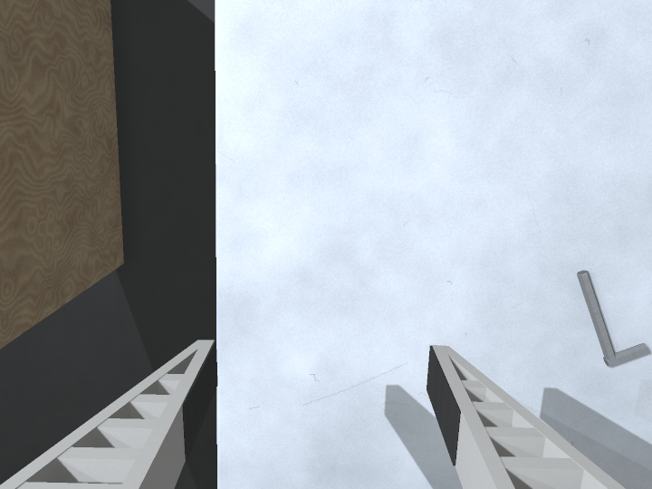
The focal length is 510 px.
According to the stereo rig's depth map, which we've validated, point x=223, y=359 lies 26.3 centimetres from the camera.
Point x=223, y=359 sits 26.3 centimetres from the camera.
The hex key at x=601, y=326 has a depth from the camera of 24.8 centimetres.
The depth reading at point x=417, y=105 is 23 centimetres.
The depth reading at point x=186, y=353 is 15.2 centimetres.
